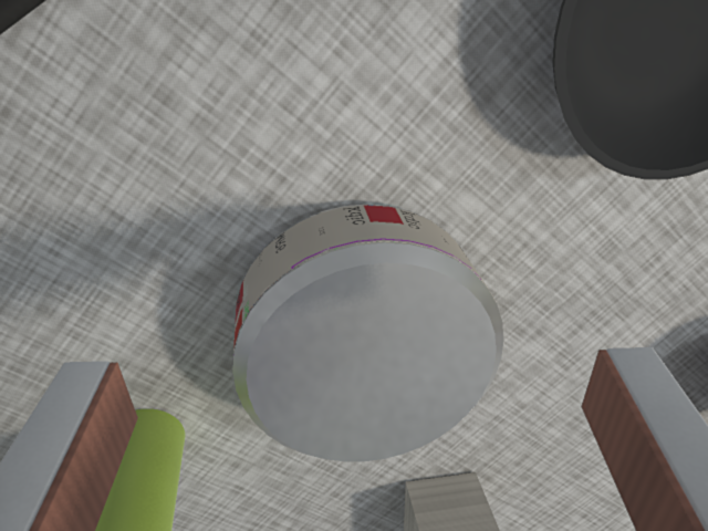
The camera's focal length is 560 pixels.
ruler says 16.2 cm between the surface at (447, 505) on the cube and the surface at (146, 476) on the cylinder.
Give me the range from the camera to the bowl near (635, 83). Approximately 22.1 cm
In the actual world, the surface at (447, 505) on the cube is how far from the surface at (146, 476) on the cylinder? 16.2 cm
